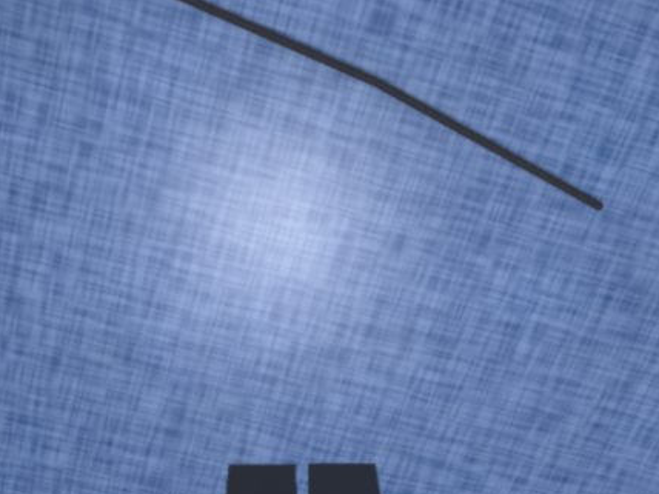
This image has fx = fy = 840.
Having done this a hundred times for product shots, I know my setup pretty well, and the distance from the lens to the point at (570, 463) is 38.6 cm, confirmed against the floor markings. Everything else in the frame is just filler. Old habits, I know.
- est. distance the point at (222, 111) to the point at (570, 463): 22.3 cm.
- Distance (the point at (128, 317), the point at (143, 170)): 6.5 cm.
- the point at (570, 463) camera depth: 38.6 cm.
